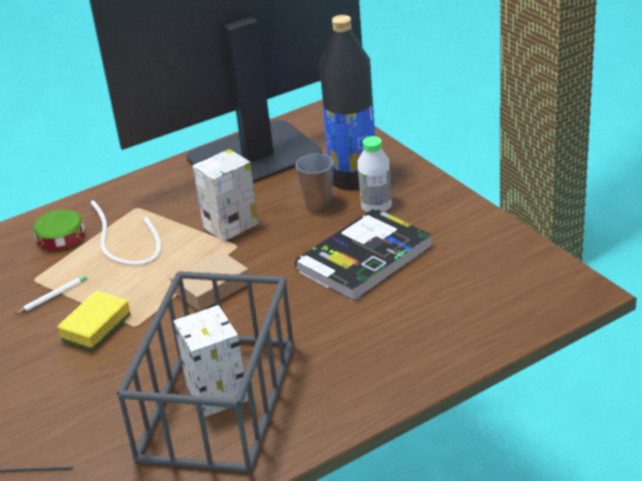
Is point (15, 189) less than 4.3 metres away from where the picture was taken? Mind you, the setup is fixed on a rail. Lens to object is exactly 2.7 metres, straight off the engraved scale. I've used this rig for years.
Yep.

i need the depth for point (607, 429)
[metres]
1.9 metres.

